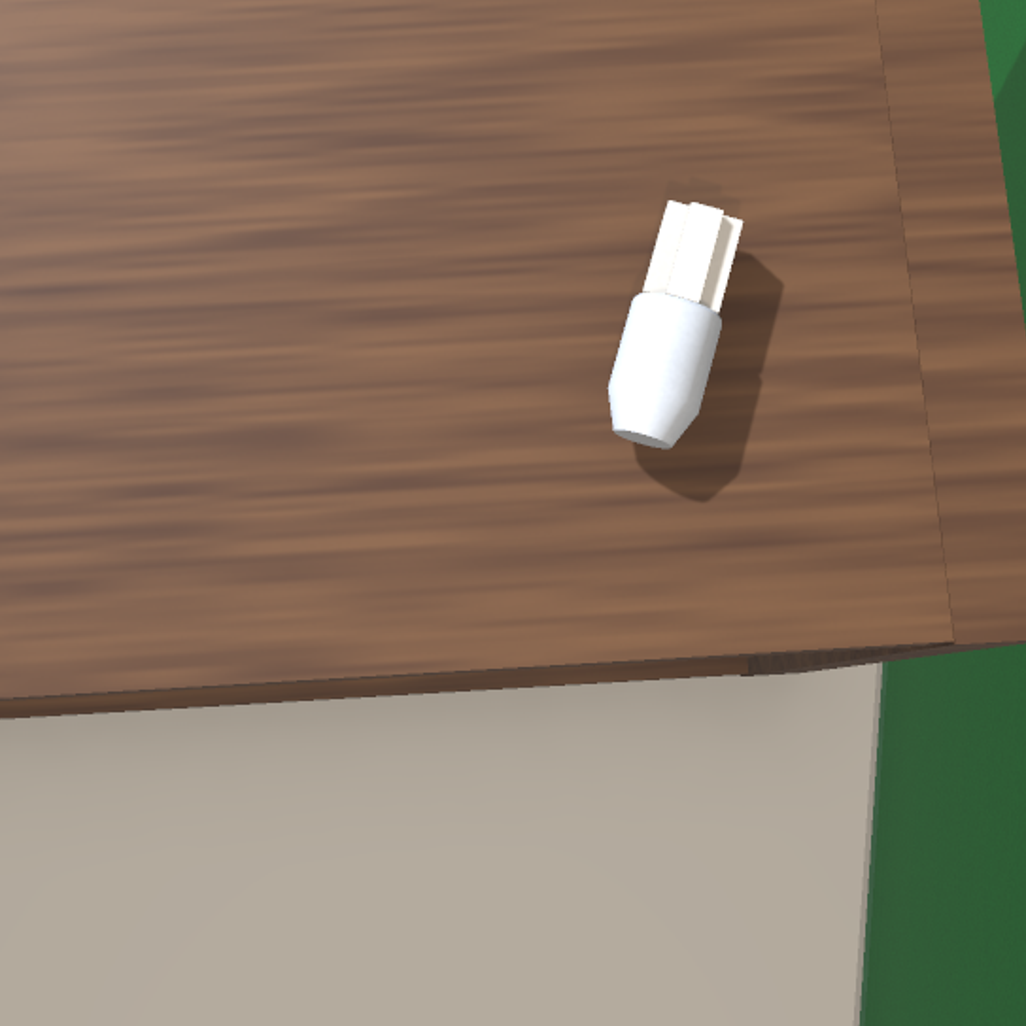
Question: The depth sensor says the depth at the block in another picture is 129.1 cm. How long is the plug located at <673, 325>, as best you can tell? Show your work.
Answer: Distance from the camera ≈ 24.8 cm
Edge pixels: (641, 443), (707, 207)
Span in the image = √((707 - 641)² + (443 - 207)²) = 245 px
Focal length ≈ 1690 px
Physical span = distance from the camera · span in the image / focal length = 24.8 · 245 / 1690 = 3.6 cm
